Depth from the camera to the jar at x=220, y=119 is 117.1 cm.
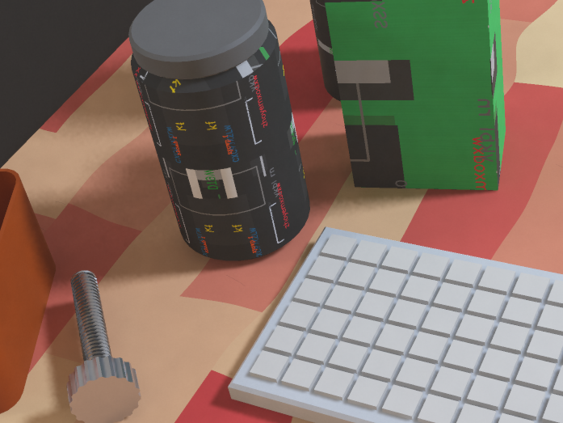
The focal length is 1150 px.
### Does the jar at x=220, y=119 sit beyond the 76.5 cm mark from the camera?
Yes

